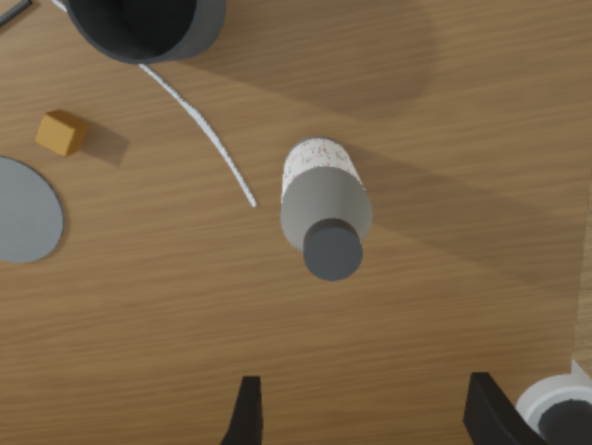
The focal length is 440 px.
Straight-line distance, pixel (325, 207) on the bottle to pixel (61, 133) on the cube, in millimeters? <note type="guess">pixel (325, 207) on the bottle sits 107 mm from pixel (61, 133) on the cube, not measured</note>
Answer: 232
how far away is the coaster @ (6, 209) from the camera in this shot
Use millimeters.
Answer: 386
